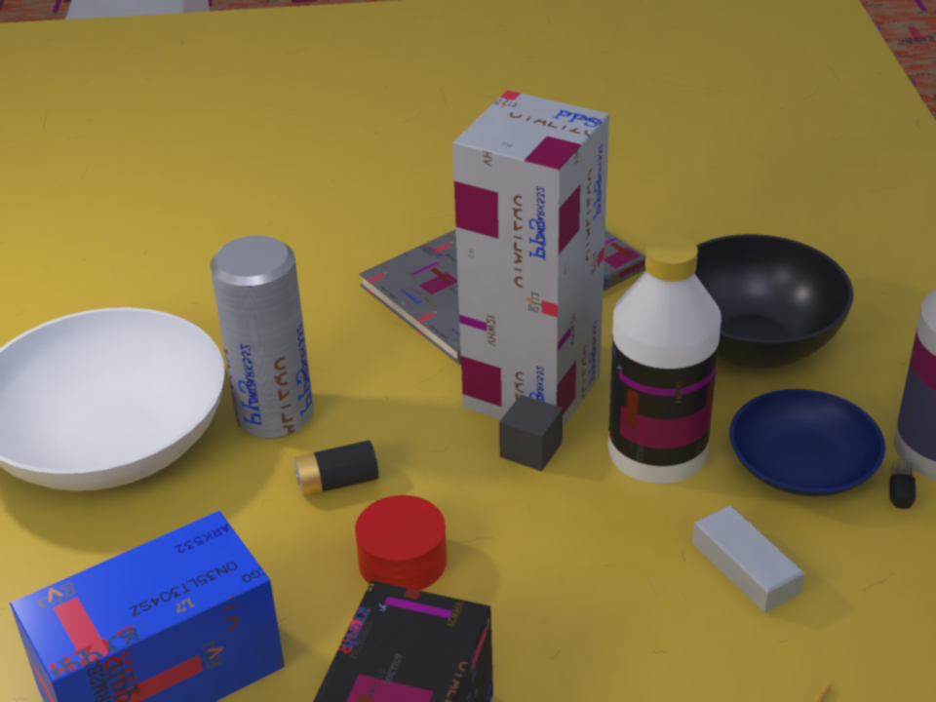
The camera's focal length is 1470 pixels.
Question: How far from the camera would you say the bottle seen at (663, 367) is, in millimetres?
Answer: 882 mm

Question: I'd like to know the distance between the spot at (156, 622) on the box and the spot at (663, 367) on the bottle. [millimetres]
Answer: 330 mm

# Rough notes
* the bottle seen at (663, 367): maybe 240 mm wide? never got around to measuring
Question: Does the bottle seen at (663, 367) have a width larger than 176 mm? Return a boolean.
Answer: false

